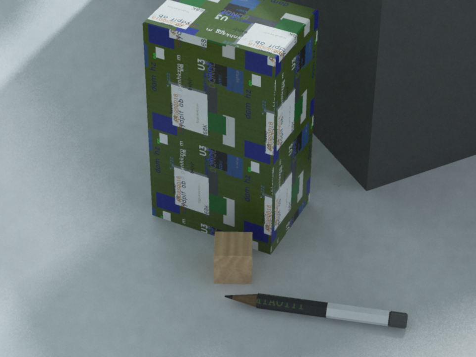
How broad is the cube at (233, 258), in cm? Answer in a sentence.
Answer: I'd say 2.5 centimetres.
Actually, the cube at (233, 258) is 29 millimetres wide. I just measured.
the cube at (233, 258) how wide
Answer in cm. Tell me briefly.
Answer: Based on your figure, 2.9 centimetres.
